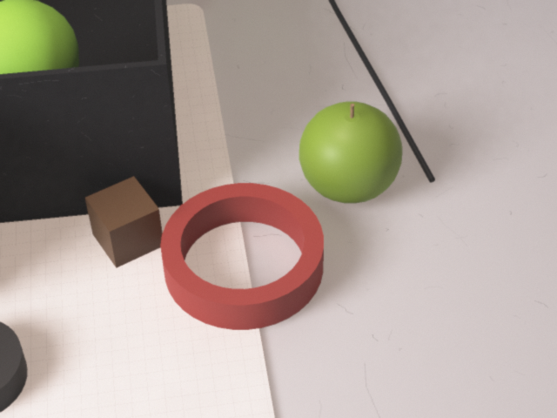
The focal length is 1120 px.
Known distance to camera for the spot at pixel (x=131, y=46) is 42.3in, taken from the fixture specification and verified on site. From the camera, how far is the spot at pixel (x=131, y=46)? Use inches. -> 42.3in
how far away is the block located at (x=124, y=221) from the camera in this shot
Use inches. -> 34in
